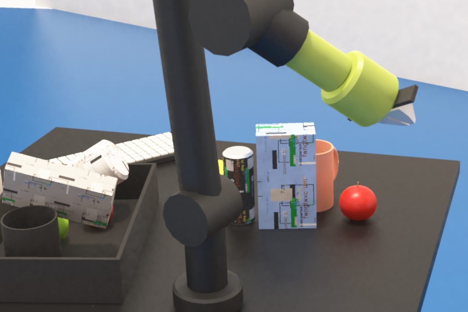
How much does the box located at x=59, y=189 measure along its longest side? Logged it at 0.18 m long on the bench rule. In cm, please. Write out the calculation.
Actual span = 18.0 cm (as stated)
No estimate is needed, so the answer is 18.0 cm.
